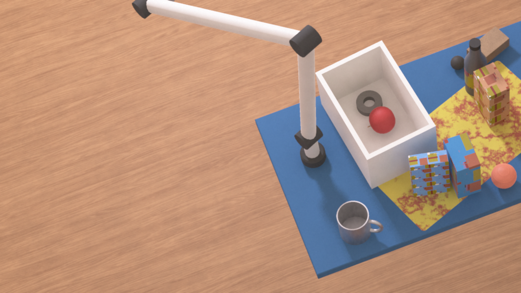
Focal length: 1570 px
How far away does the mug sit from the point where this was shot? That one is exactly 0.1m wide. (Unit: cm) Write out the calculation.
Real span = 10.0 cm (given)
Opposite edges: (340, 207), (368, 238)
Apparent span = √((368 − 340)² + (238 − 207)²) = 42 px
Depth = focal length × real span ÷ apparent span = 1570 × 10.0 ÷ 42 = 373.8 cm
